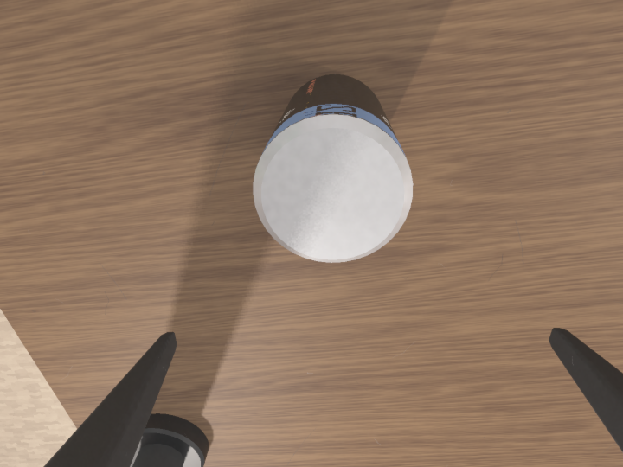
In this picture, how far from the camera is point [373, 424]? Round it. 41 centimeters
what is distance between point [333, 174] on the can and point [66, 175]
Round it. 24 centimeters
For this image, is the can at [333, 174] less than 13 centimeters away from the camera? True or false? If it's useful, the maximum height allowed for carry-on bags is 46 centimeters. false
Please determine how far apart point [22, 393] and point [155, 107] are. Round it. 183 centimeters
